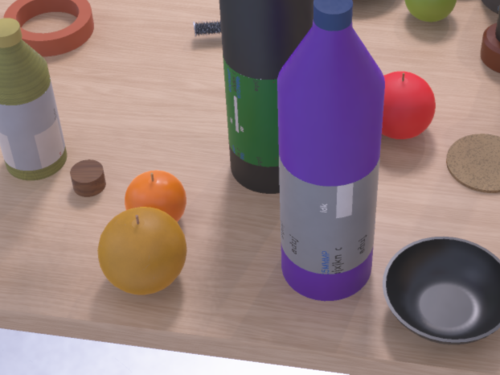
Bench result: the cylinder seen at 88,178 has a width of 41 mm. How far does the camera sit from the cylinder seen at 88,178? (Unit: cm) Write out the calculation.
True span = 4.1 cm (your figure)
Endpoints: (71, 181), (103, 175)
Span in pixels = √((103 - 71)² + (181 - 175)²) = 33 px
Focal length ≈ 1000 px
Depth = focal length · true span / span in pixels = 1000 · 4.1 / 33 = 124.2 cm
